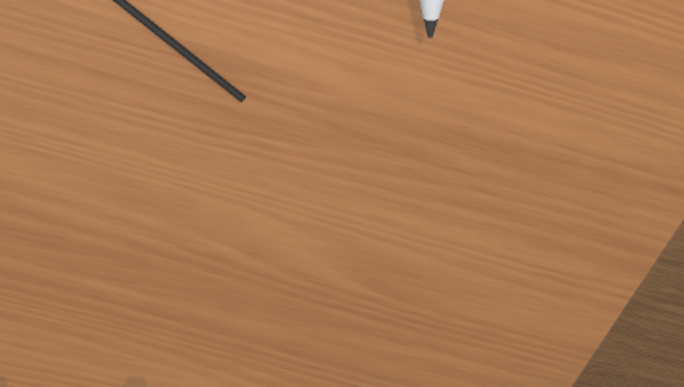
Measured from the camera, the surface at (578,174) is 393 mm away.
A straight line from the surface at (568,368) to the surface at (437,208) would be 114 mm long.
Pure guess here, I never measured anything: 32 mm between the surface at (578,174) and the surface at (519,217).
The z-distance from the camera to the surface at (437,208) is 397 mm.
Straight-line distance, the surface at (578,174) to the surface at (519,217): 30 mm.
